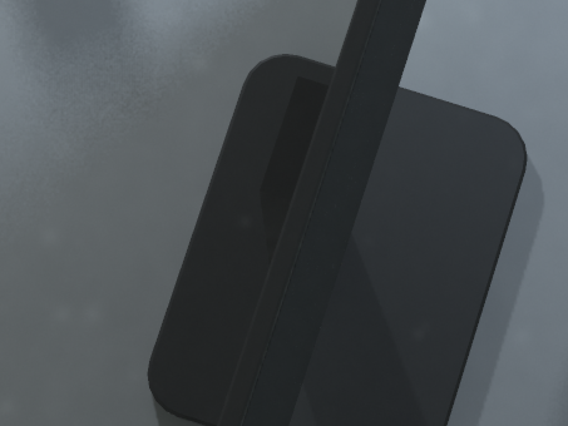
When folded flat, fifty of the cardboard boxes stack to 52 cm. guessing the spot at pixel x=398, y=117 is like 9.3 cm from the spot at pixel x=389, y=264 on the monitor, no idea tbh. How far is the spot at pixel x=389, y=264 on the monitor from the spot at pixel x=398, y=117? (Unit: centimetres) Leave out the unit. 8.7
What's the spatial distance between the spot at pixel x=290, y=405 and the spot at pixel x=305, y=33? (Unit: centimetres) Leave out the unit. 27.2
